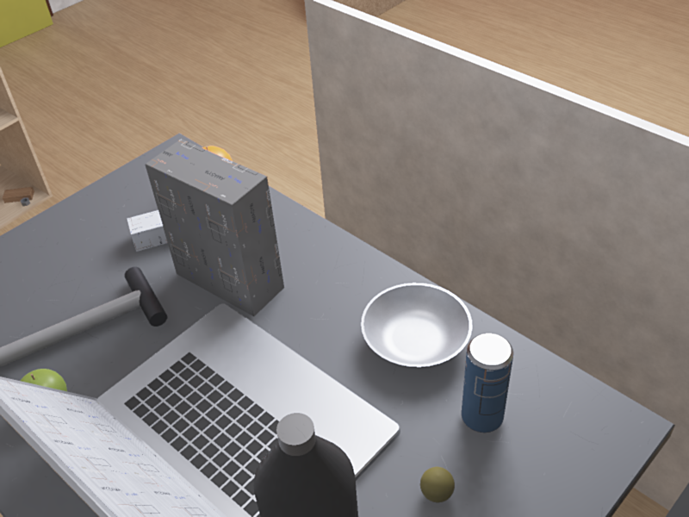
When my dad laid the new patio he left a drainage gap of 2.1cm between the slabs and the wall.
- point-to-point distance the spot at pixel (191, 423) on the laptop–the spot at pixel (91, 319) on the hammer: 24.2cm
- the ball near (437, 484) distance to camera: 87.5cm
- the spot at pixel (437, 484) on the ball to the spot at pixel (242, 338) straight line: 35.1cm
